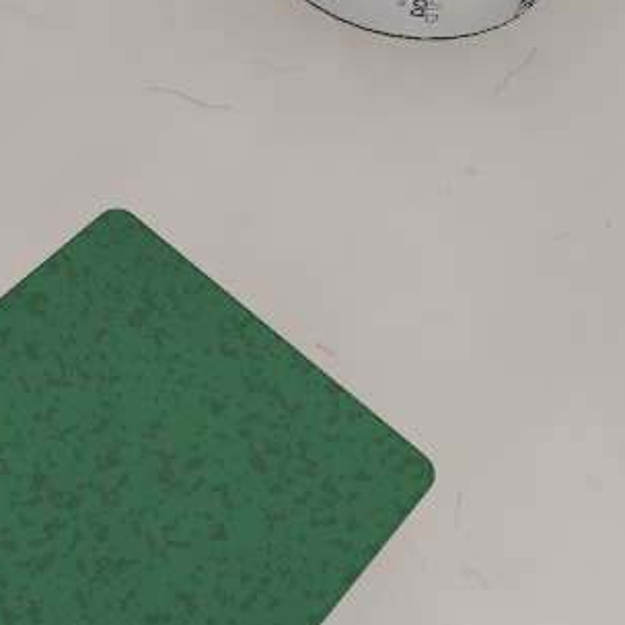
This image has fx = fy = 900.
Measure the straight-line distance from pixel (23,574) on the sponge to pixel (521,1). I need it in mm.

183 mm

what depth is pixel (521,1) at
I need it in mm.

232 mm

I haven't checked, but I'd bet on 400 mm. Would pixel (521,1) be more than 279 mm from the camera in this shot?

no

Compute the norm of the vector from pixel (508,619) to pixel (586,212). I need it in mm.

97 mm

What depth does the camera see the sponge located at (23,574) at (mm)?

127 mm

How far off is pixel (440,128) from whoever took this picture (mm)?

224 mm

